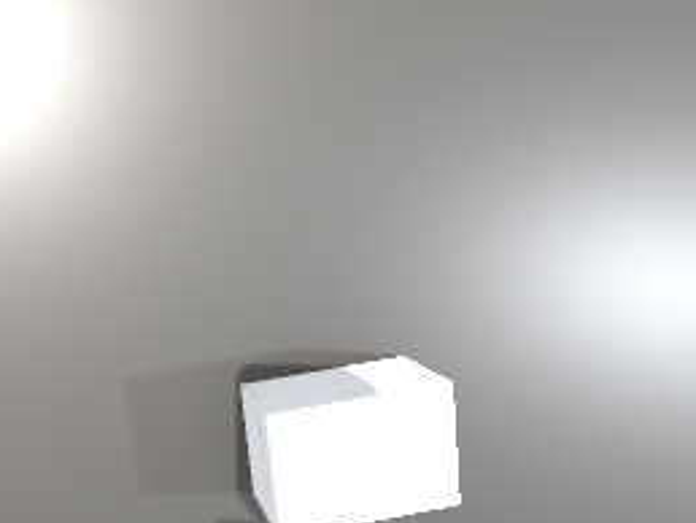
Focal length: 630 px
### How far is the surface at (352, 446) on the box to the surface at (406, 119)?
123 millimeters

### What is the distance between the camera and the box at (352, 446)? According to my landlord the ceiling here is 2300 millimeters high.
225 millimeters

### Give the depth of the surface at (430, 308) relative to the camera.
273 millimeters

